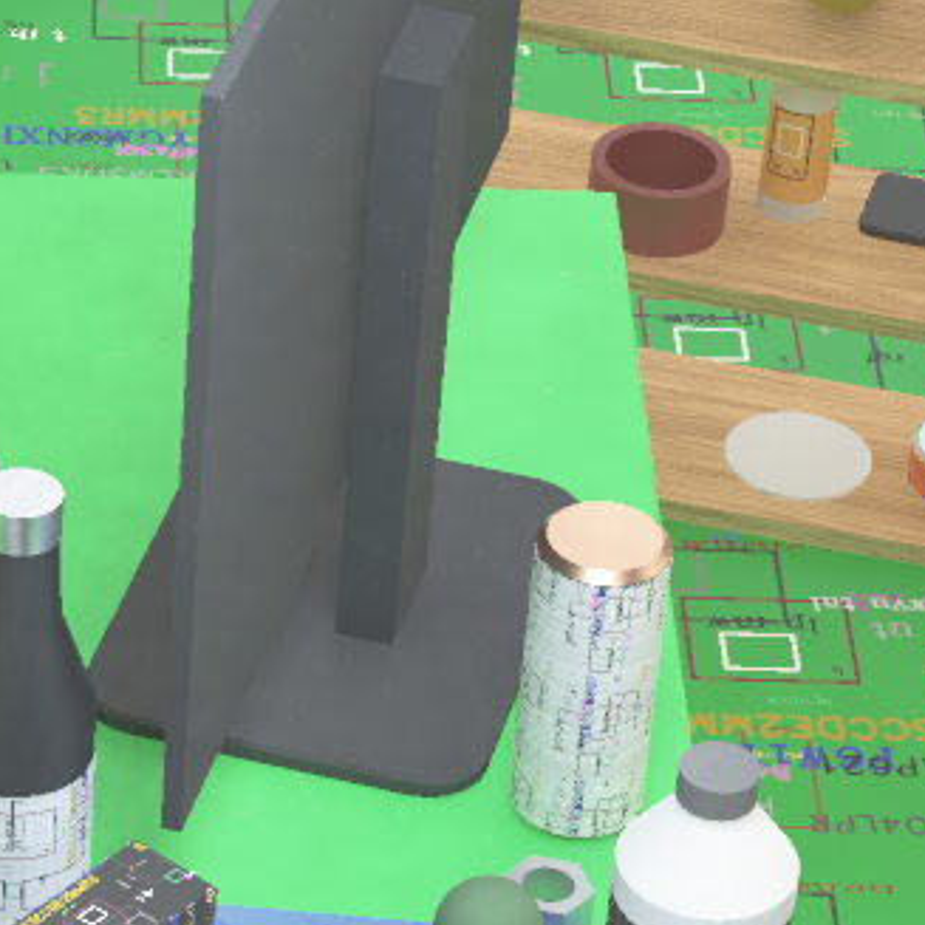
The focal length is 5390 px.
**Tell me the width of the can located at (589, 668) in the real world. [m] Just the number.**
0.05

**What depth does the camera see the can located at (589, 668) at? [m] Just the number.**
2.09

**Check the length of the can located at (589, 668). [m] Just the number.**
0.14

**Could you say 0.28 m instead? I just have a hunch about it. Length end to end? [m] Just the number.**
0.14

